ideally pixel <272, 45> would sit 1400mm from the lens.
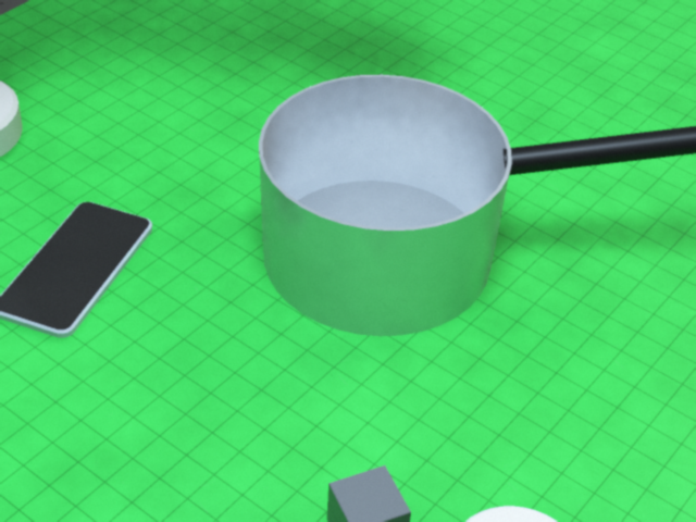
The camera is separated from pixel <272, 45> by 1281mm.
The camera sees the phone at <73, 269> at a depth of 1011mm.
